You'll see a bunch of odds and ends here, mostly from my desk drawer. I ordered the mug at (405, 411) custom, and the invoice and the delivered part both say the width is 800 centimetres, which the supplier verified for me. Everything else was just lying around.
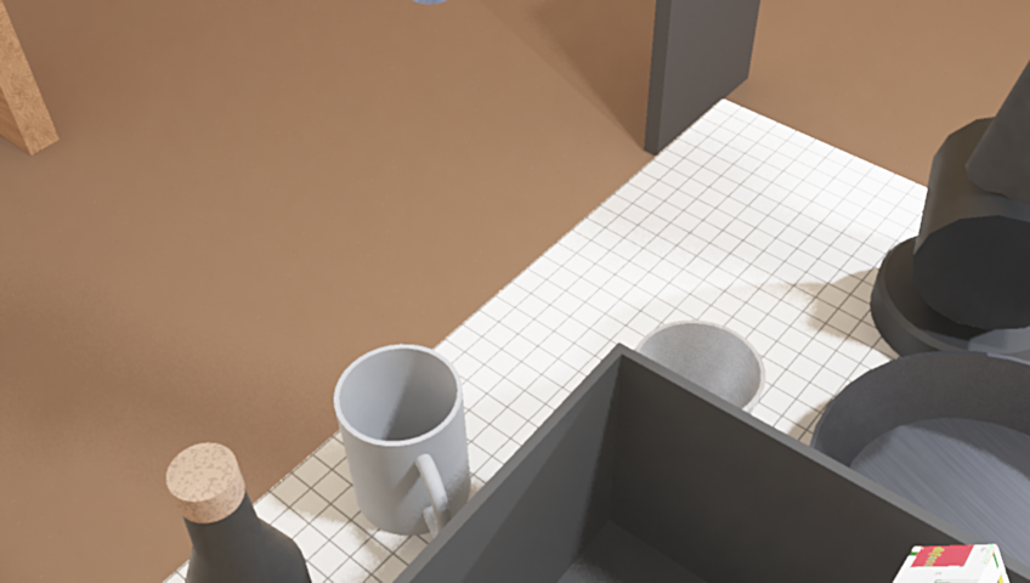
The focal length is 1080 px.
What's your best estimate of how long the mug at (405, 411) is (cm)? 12.4 centimetres
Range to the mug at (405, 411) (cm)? 73 centimetres
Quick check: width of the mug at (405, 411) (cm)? About 7.5 centimetres, going by the photo. Is 800 centimetres a typo?
